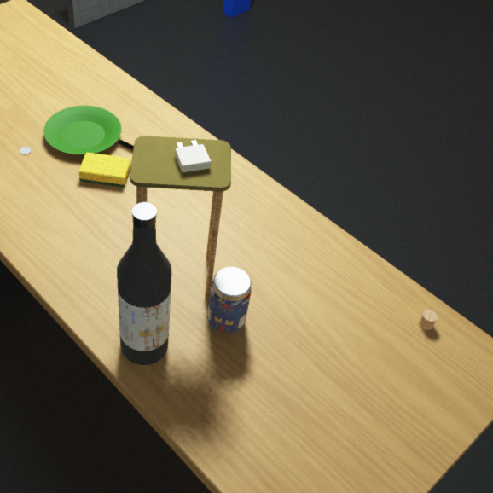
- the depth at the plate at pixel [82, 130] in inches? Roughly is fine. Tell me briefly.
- Approximately 55 inches.
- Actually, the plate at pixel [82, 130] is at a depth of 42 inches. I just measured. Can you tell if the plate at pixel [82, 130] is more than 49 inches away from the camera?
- no
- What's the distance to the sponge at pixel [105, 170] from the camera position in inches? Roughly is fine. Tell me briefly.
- That's 39 inches.
